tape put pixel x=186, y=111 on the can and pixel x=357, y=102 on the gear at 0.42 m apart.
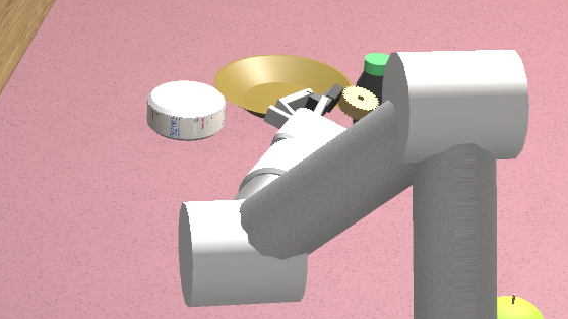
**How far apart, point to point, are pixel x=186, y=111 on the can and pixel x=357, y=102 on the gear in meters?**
0.42 m.

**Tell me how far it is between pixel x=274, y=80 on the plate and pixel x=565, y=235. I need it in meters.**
Around 0.43 m.

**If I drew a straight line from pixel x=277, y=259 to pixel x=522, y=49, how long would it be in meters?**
Around 0.97 m.

